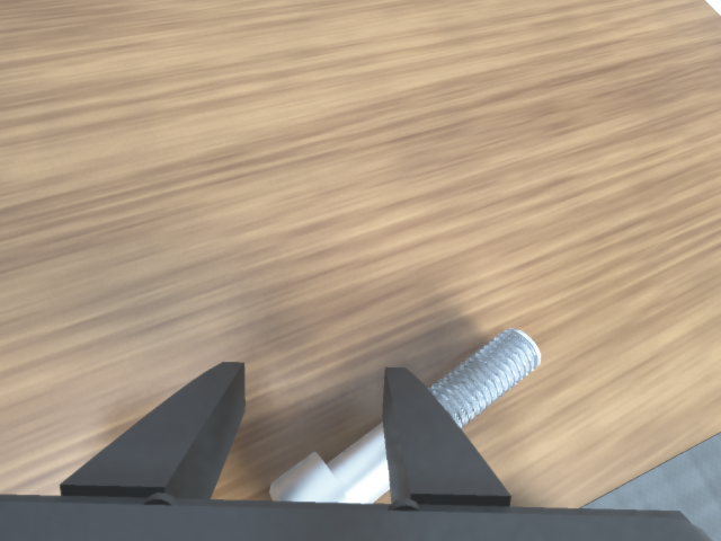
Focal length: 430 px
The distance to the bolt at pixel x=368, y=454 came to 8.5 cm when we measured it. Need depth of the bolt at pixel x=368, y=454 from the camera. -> 8.5 cm
